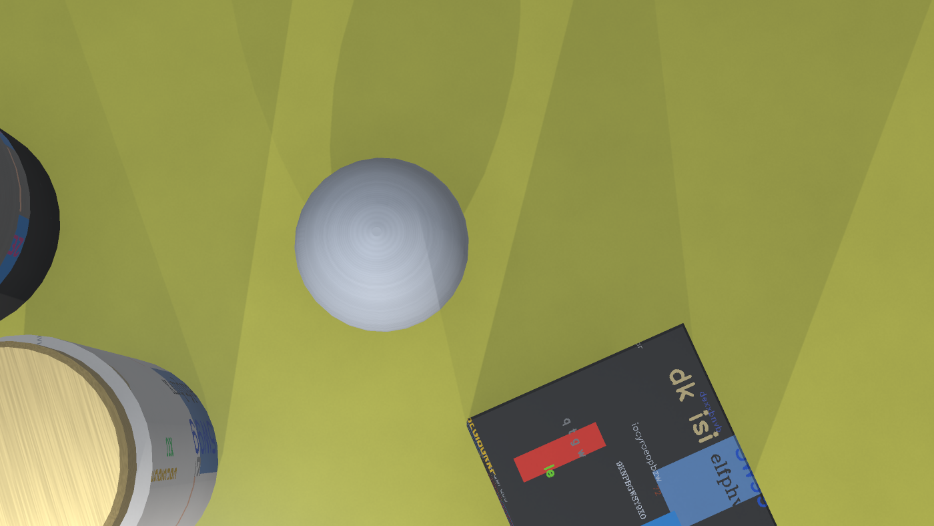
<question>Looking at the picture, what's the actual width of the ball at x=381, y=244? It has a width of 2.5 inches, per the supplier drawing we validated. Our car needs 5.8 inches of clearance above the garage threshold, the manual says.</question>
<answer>2.5 inches</answer>
